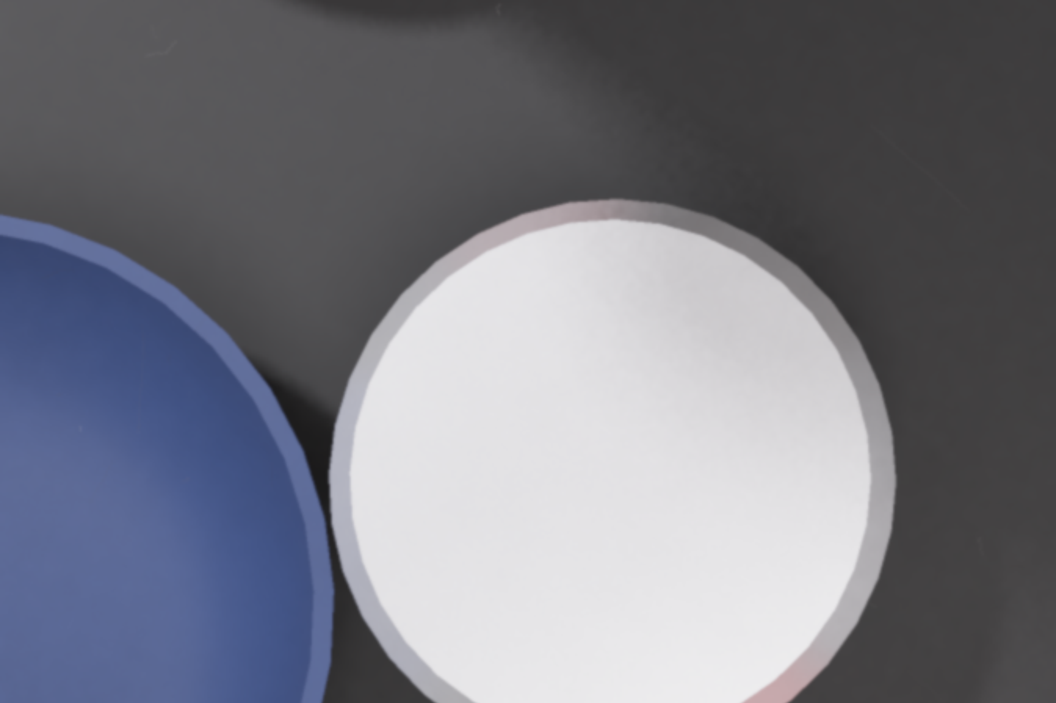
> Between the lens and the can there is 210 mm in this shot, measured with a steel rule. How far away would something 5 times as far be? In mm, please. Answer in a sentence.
That would be 1050 mm.
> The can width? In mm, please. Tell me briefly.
66 mm wide.
